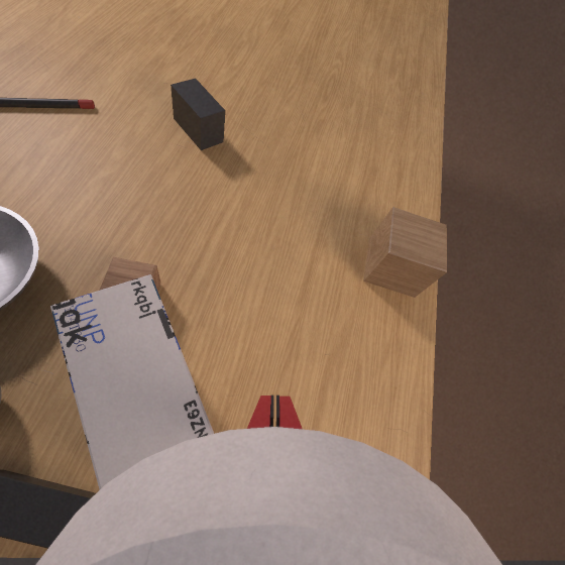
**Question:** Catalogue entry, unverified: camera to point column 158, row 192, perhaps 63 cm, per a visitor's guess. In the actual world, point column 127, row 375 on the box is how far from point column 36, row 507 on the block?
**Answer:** 9.7 cm

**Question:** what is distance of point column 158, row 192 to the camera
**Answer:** 29.7 cm

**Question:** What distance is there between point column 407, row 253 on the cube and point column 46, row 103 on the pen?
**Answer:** 34.2 cm

